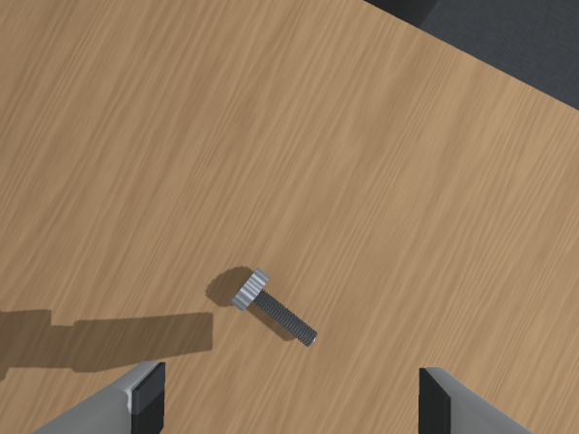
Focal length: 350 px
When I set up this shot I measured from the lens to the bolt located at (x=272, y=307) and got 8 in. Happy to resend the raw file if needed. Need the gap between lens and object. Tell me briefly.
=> You said it's 8 in.
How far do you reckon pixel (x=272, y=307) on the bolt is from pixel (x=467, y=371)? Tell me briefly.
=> 5.3 in
